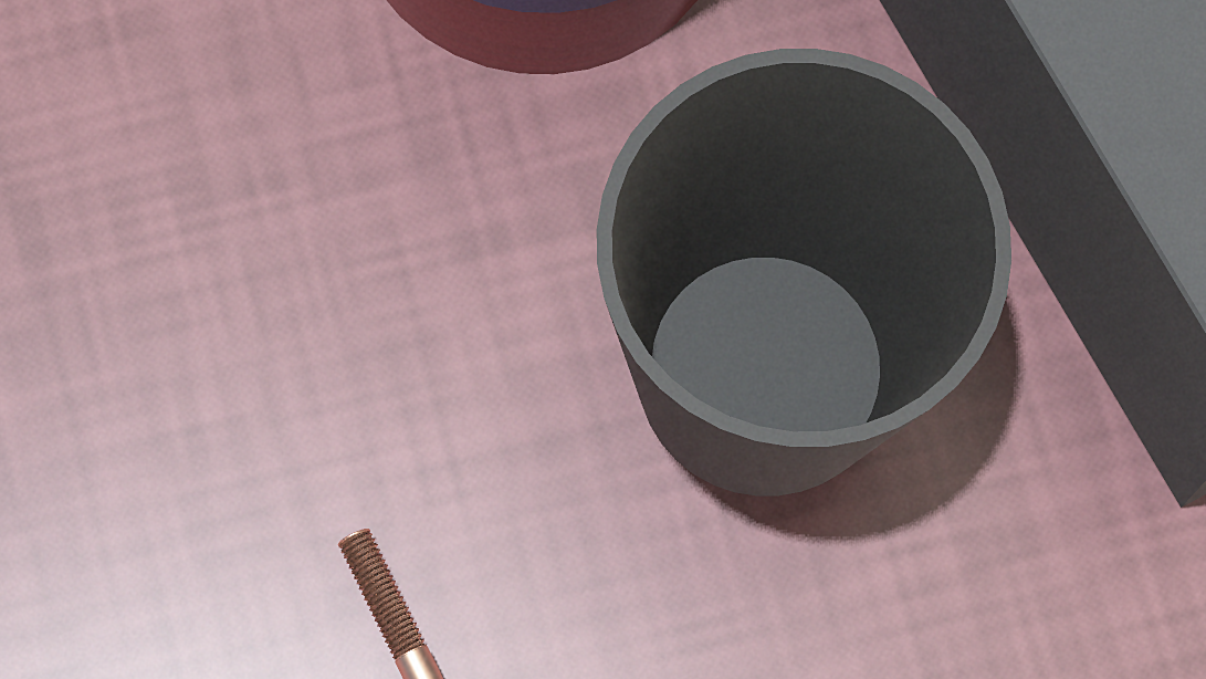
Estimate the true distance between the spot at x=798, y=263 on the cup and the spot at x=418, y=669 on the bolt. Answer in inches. 4.9 inches
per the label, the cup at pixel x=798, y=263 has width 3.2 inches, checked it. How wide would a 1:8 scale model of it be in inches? 0.4 inches
